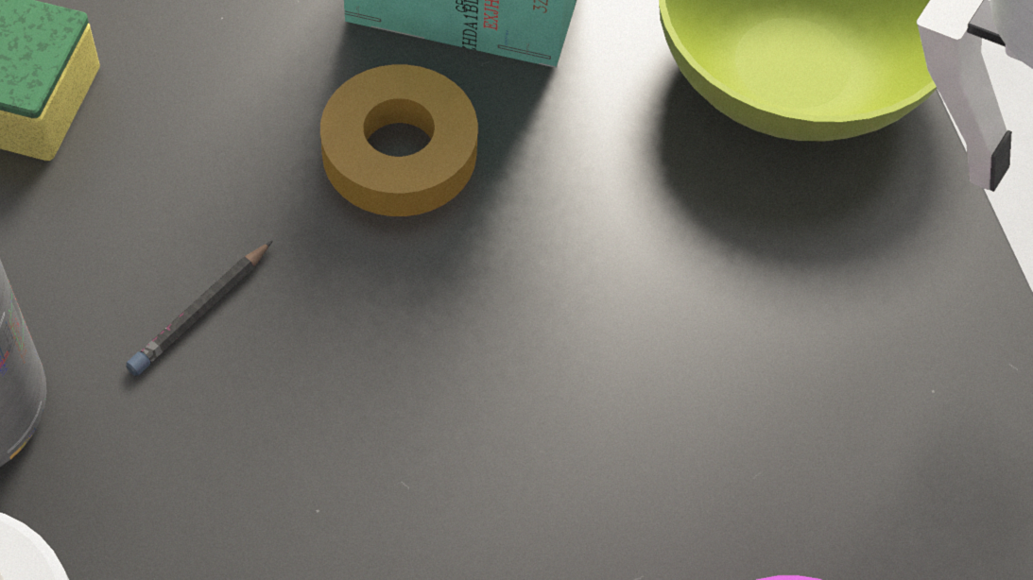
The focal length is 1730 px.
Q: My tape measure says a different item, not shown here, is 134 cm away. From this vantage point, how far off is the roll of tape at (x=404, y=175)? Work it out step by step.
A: Physical size ~ 6.9 cm
Opposite edges: (320, 140), (476, 140)
Apparent size = 476 - 320 = 156 px
Distance from the camera = focal length * physical size / apparent size = 1730 * 6.9 / 156 = 76.5 cm
